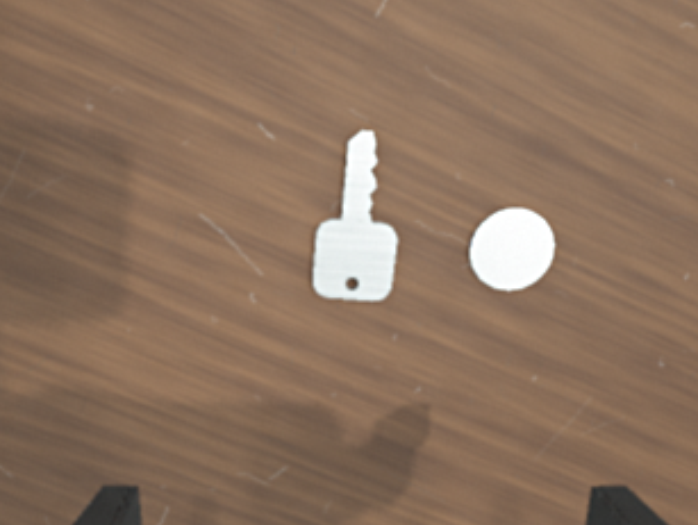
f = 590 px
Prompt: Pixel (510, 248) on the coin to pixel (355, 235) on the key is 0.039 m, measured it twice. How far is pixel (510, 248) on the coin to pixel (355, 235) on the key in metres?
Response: 0.039 m.

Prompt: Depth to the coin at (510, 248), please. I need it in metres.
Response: 0.151 m.

